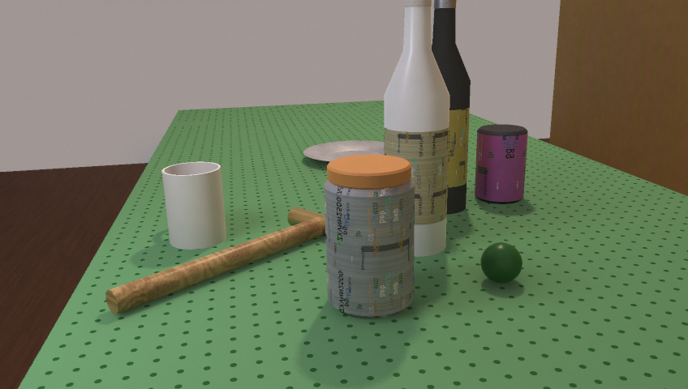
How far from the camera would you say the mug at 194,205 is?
Roughly 0.727 m
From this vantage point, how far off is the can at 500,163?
Roughly 0.871 m
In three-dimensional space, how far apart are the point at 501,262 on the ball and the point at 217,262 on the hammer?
Roughly 0.304 m
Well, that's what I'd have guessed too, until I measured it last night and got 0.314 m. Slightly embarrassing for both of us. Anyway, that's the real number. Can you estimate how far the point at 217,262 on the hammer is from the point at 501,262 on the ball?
0.314 m
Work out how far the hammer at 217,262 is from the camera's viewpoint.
Roughly 0.671 m
